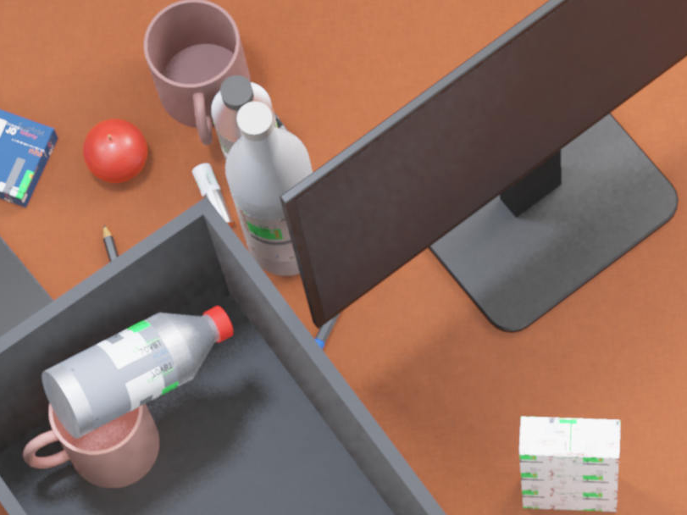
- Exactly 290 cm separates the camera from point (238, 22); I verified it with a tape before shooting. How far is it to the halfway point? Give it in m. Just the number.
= 1.45
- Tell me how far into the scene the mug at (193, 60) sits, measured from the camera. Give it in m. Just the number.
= 2.89
